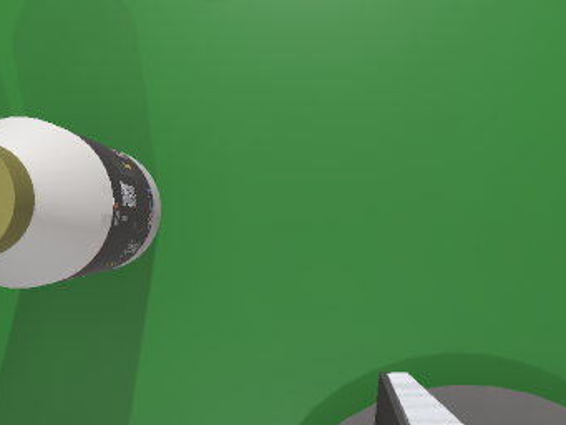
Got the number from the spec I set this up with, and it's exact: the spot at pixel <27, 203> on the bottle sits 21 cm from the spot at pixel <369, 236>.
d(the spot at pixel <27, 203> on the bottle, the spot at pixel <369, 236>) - 21 cm
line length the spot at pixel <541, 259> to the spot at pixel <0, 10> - 33 cm
